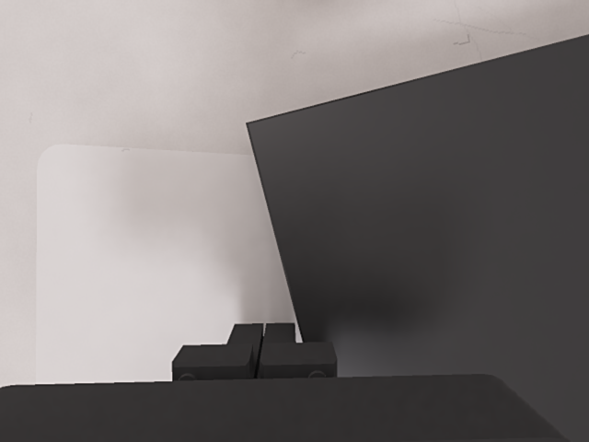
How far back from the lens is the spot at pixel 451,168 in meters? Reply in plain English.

I'd say 0.125 meters.

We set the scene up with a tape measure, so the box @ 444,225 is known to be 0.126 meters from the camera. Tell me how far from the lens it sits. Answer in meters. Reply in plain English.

Depth: 0.126 meters.

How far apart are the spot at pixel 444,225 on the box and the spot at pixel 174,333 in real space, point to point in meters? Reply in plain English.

I get 0.118 meters.

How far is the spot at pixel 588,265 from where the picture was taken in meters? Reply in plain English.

The depth is 0.127 meters.

